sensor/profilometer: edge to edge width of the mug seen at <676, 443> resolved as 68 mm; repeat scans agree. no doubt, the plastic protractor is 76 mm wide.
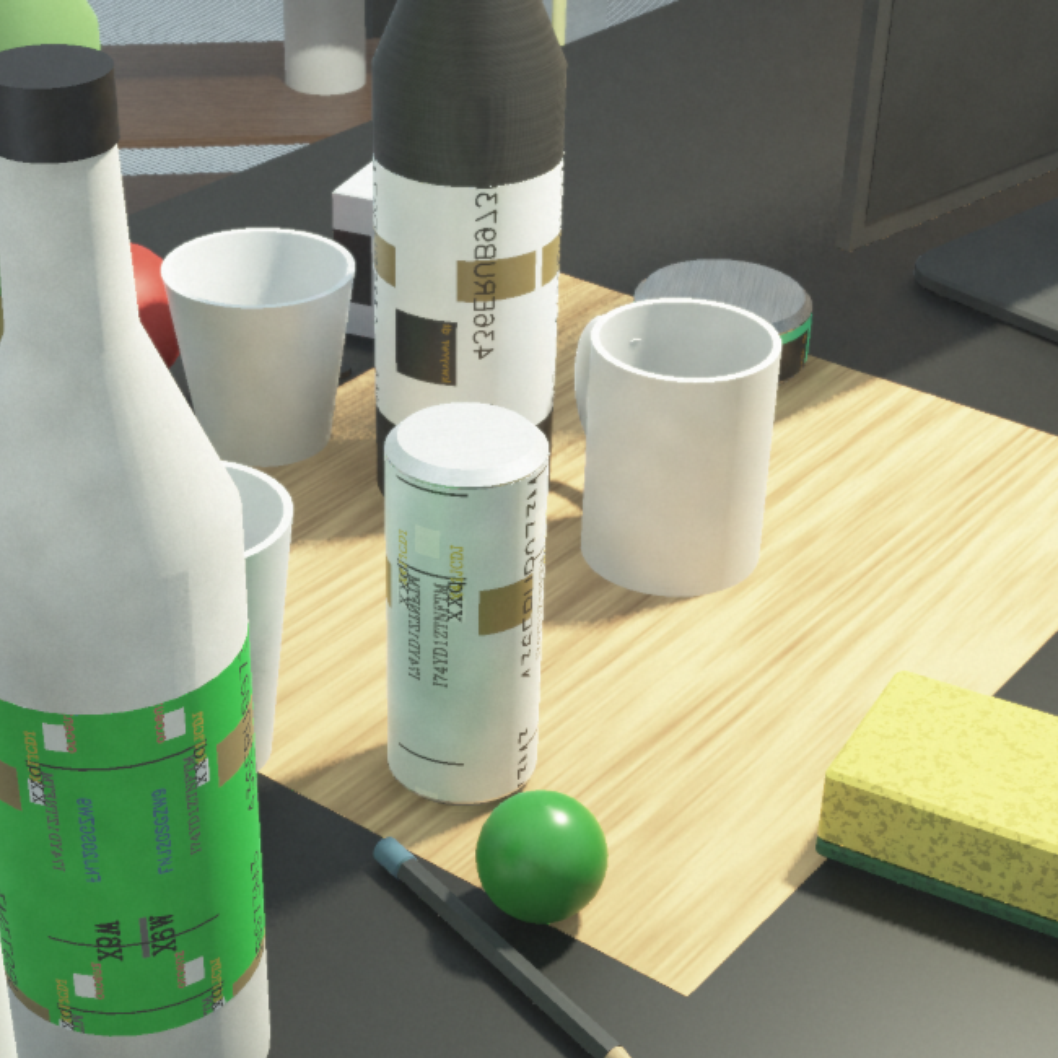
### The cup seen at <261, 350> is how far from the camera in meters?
0.85 m

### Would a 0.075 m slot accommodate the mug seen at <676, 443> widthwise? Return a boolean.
true

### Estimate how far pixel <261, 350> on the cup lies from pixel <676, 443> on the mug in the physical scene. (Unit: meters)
0.182 m

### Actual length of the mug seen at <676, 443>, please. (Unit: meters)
0.115 m

